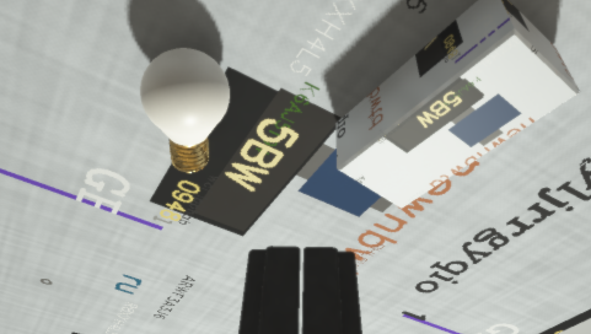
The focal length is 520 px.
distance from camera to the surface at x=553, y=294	0.233 meters
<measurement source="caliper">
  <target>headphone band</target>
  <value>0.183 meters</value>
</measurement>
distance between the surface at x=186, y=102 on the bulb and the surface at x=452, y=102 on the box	0.068 meters
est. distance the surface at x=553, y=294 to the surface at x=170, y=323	0.188 meters
